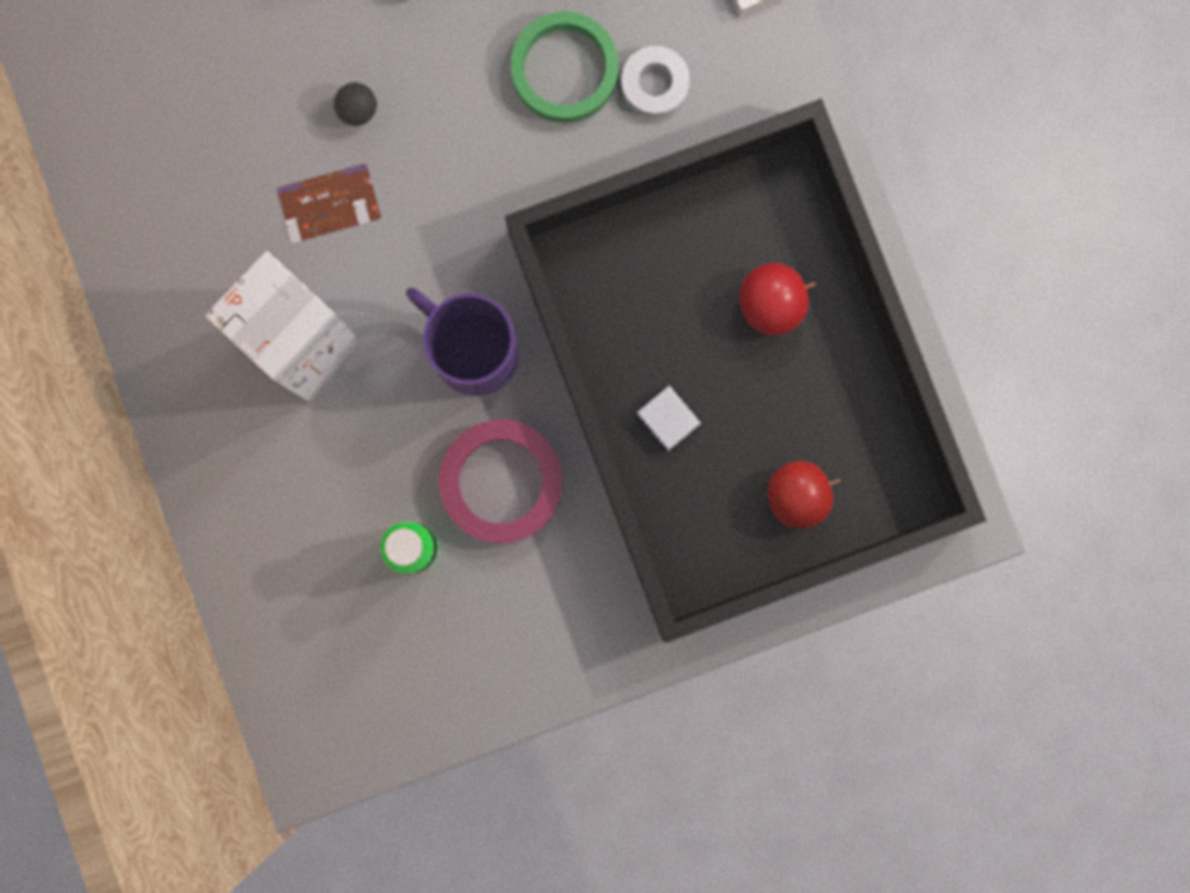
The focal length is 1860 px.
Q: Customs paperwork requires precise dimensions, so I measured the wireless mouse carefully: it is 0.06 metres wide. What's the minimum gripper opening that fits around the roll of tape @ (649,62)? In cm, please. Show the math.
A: Depth ≈ 170.2 cm
Edge pixels: (621, 81), (688, 81)
Span in the image = 688 - 621 = 67 px
Actual span = depth · span in the image / focal length = 170.2 · 67 / 1860 = 6.1 cm
